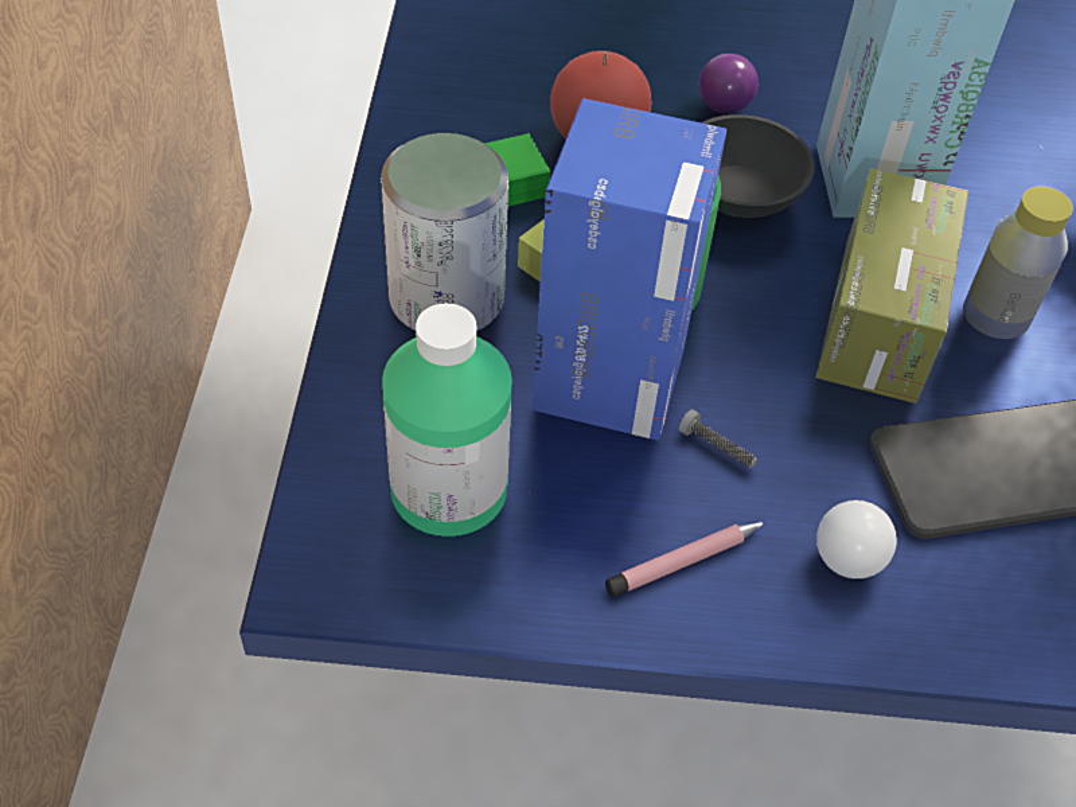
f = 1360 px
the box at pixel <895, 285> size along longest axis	141mm
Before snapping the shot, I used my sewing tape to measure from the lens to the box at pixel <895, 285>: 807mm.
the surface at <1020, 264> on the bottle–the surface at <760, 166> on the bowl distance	208mm
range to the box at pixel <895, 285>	807mm
